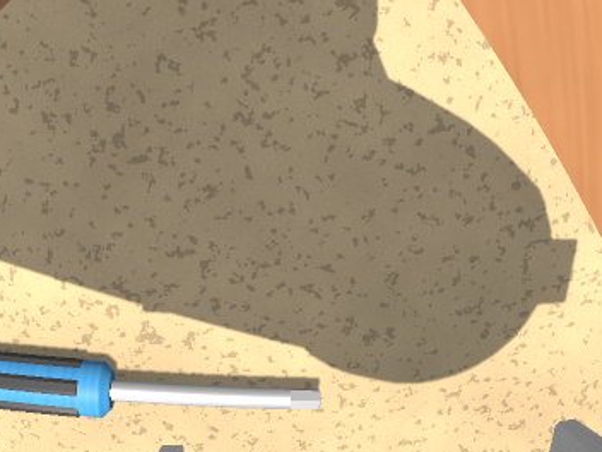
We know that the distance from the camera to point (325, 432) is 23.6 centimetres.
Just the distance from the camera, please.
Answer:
23.6 centimetres
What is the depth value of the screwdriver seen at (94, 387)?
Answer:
19.9 centimetres
